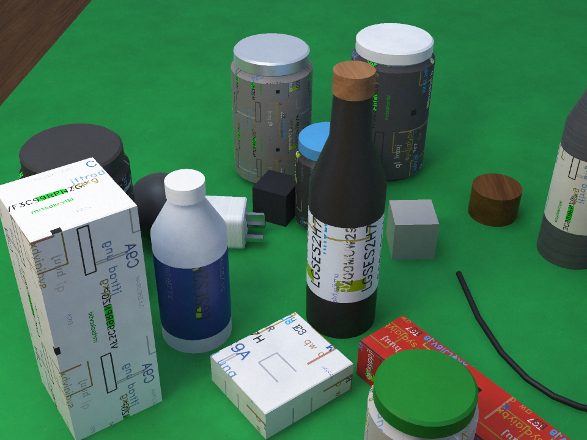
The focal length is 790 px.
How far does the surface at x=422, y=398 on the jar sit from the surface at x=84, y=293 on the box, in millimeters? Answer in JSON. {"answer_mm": 225}
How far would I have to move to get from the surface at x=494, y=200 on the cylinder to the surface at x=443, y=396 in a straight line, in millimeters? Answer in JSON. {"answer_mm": 334}
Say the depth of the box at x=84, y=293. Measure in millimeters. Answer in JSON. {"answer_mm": 513}
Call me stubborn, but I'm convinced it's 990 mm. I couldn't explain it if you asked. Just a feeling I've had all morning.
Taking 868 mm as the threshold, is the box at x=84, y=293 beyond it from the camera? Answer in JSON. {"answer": false}
